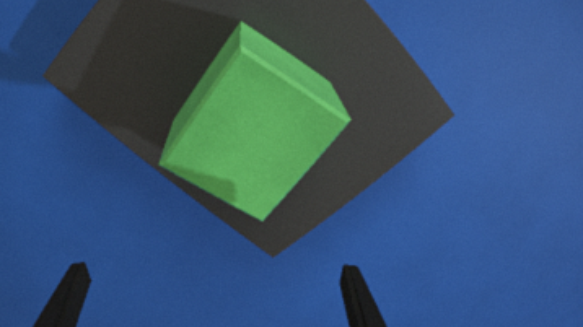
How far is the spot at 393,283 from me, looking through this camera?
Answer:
I'd estimate 28 cm.
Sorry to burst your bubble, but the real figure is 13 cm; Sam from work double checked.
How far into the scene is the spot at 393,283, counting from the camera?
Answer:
That's 13 cm.
